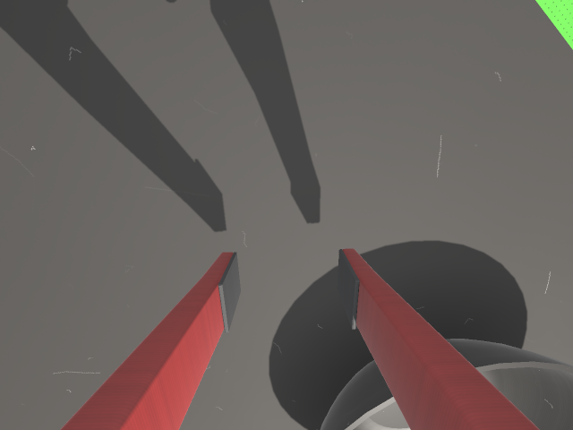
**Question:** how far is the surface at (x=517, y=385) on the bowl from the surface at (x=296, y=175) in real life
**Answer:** 18.5 cm

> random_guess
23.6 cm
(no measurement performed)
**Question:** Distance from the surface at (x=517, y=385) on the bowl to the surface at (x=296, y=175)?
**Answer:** 18.5 cm

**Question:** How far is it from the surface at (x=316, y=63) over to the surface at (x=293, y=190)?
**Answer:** 5.4 cm

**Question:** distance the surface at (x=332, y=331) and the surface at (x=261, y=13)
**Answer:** 16 cm

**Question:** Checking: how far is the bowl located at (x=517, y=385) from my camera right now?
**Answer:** 13.3 cm

